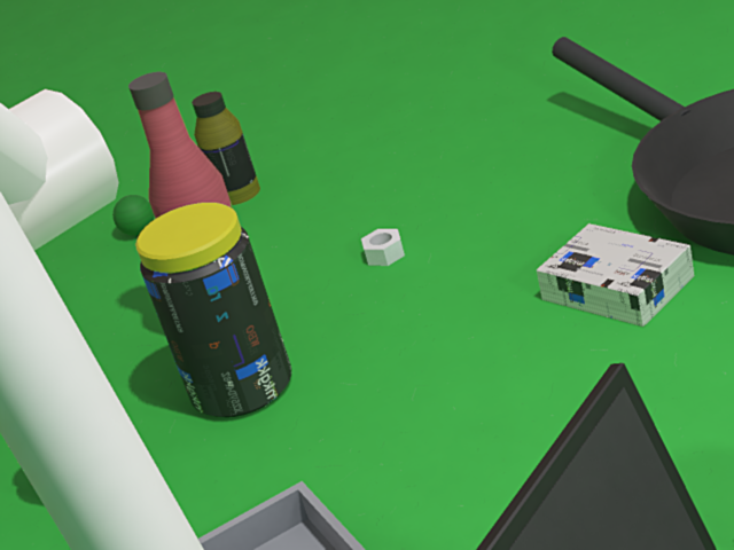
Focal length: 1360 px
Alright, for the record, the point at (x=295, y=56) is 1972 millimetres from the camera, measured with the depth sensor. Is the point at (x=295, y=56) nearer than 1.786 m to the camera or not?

no

